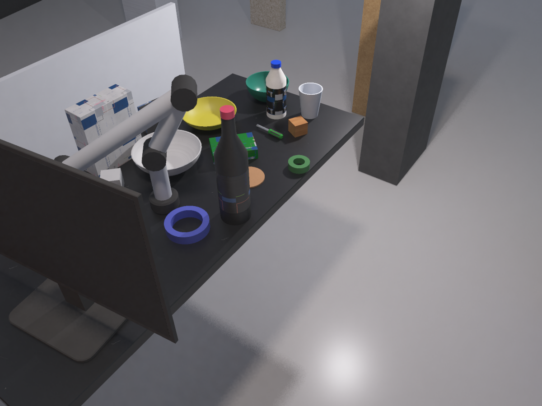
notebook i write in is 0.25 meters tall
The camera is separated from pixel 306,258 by 2.14 meters.
